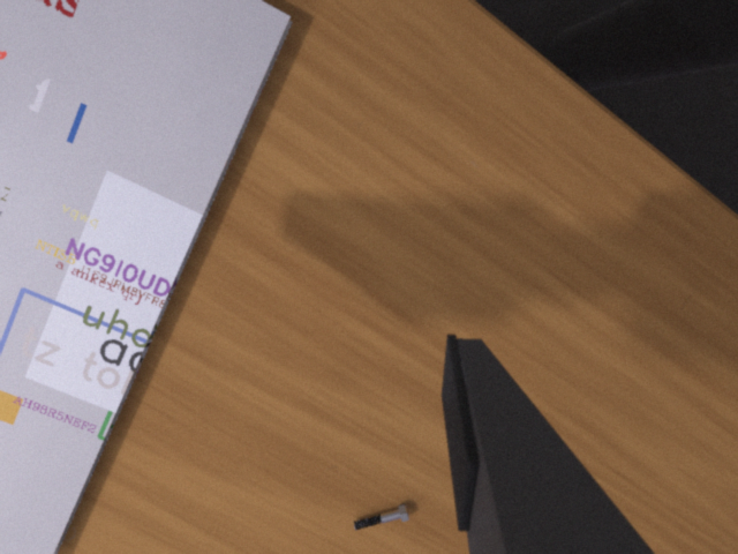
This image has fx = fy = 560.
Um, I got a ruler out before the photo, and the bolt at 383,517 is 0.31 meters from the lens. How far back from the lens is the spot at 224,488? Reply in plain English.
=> The depth is 0.306 meters.
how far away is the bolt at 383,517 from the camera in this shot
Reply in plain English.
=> 0.31 meters.
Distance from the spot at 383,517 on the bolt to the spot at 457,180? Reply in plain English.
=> Straight line: 0.188 meters.
